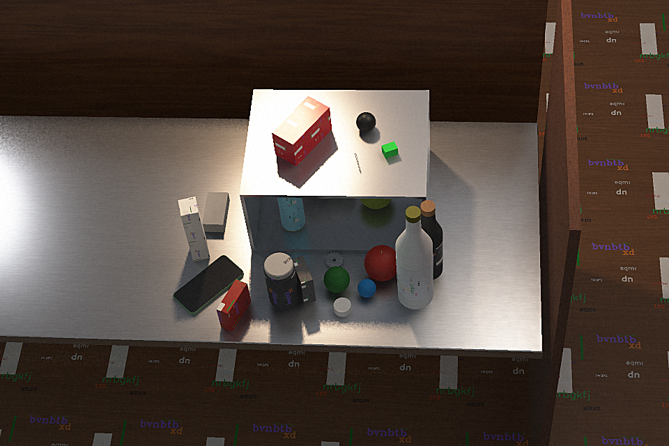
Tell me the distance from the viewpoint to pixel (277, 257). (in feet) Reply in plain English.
The distance between the lens and pixel (277, 257) is 8.9 ft.

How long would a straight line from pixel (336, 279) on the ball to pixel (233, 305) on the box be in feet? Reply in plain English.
The vector from pixel (336, 279) on the ball to pixel (233, 305) on the box has a length of 0.7 ft.

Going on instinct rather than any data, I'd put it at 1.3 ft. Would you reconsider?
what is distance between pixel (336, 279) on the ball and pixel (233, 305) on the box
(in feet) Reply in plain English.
The straight-line distance between pixel (336, 279) on the ball and pixel (233, 305) on the box is 0.7 ft.

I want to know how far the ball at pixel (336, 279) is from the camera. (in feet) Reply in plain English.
The ball at pixel (336, 279) sits 9.1 ft from the camera.

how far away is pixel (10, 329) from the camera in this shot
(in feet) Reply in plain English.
Along the camera's viewing axis, pixel (10, 329) is 9.2 ft out.

